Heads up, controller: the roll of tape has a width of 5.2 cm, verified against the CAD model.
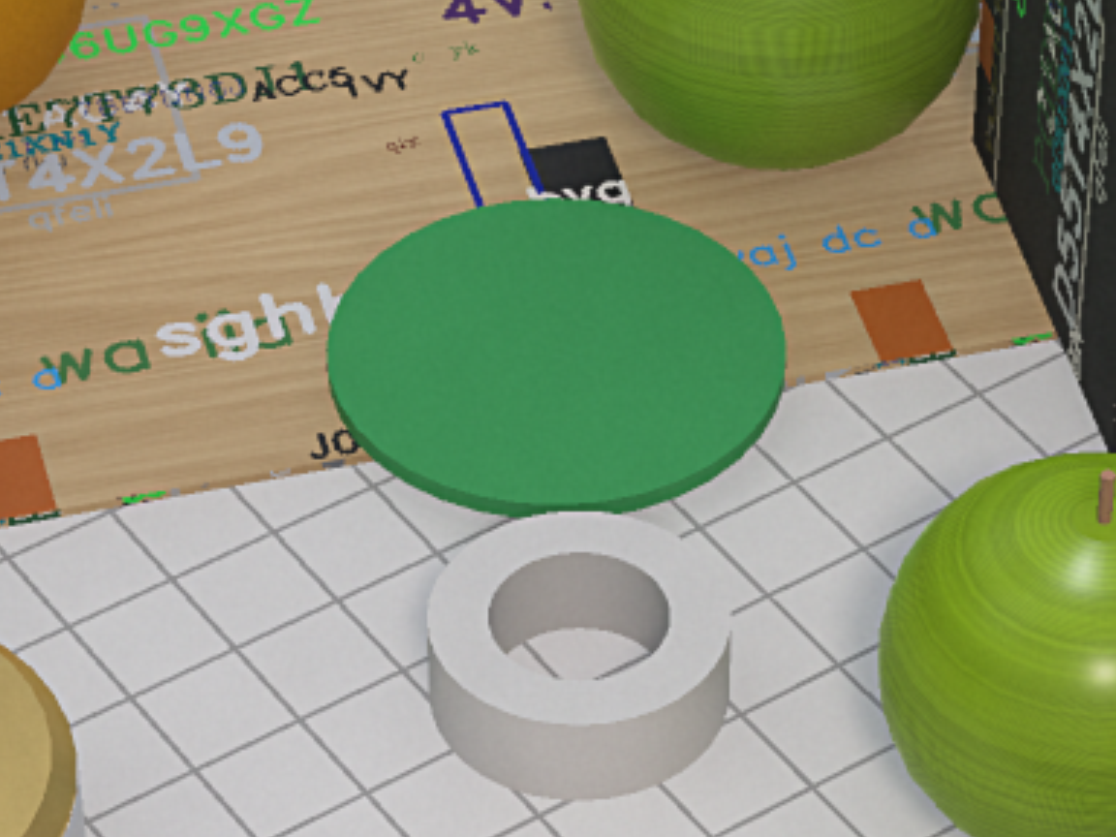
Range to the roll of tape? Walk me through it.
Physical size: about 5.2 cm (your figure)
Opposite edges: (428, 656), (728, 656)
Size in the image = 728 - 428 = 300 px
Focal length: about 5240 px
Distance = focal length * physical size / size in the image = 5240 * 5.2 / 300 = 90.8 cm
